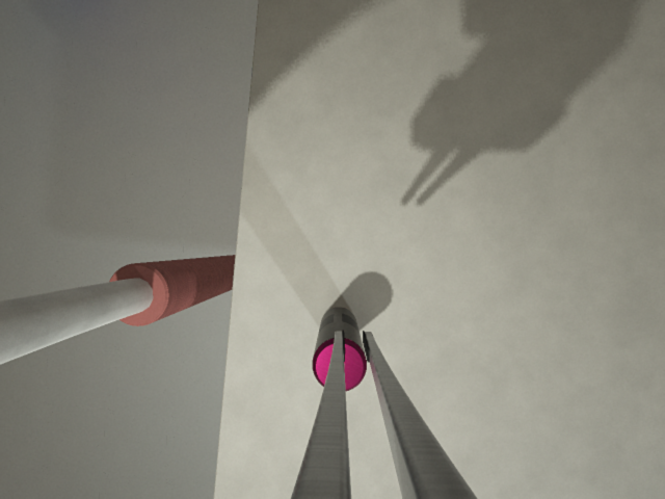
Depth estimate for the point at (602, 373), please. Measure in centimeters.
37.4 centimetres
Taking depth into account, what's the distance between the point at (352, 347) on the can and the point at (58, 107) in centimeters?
190.8 centimetres
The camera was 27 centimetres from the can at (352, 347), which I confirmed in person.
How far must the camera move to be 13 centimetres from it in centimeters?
14 centimetres
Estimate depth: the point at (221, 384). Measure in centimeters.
141.8 centimetres
